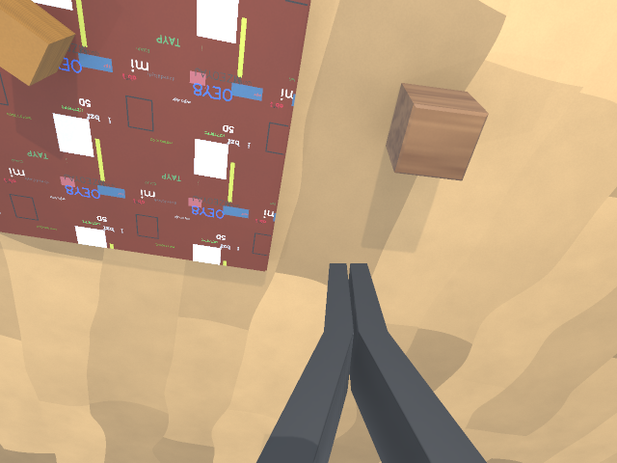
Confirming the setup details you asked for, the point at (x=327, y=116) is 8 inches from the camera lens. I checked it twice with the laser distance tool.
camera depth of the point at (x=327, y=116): 8 inches
